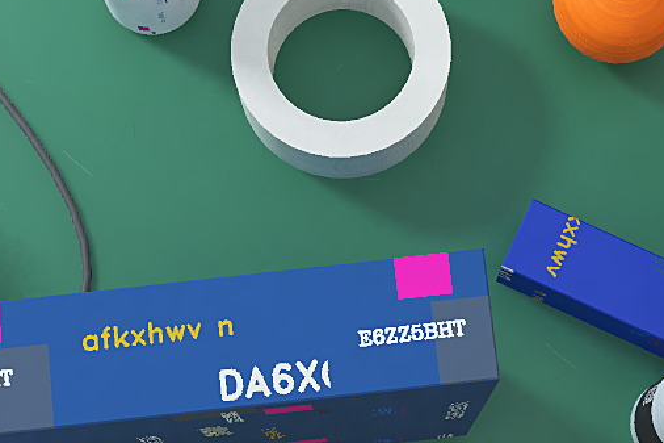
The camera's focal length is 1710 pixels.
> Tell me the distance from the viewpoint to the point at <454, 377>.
~62.8 cm
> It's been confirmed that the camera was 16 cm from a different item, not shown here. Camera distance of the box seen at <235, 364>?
~63.1 cm
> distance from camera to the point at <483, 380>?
~62.8 cm
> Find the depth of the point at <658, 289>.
~85.5 cm
